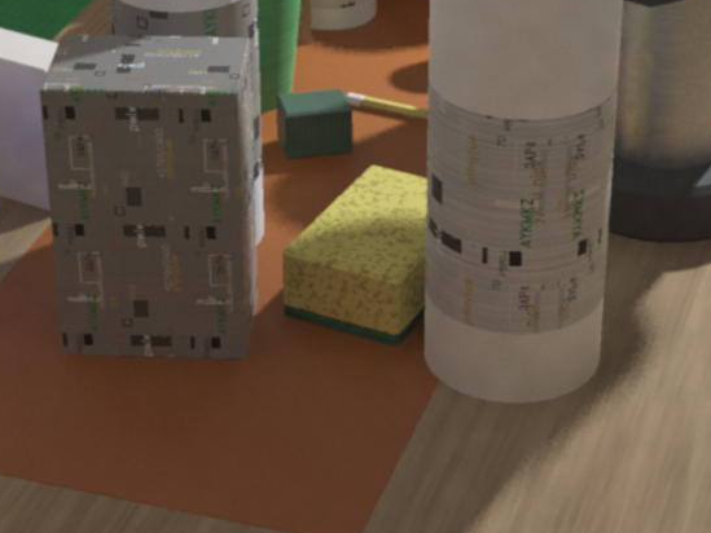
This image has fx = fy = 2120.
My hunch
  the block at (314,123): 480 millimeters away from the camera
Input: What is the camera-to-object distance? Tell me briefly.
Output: Depth: 1230 millimeters.
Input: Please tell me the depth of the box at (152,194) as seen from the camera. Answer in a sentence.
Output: It's roughly 1016 millimeters from the lens.
